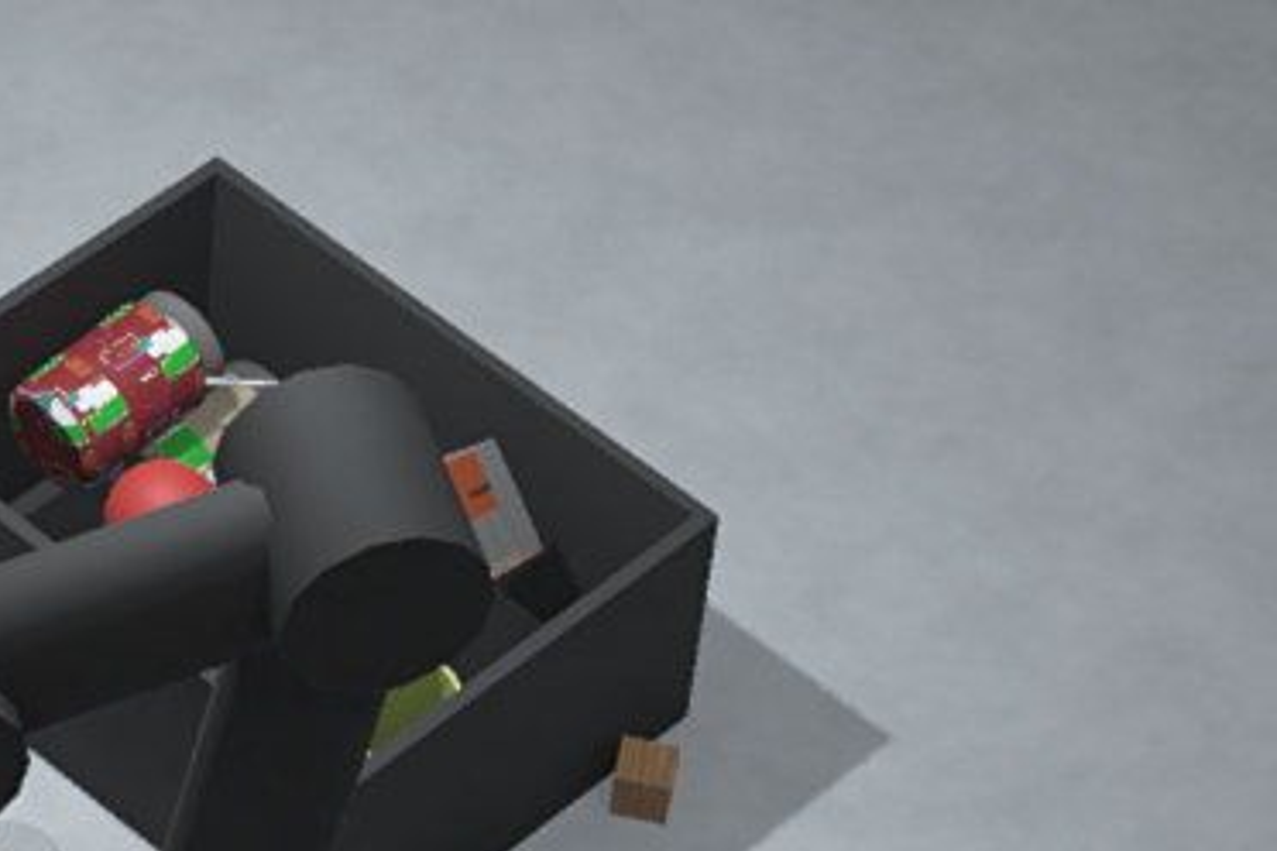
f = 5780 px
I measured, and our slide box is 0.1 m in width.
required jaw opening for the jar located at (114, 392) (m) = 0.07
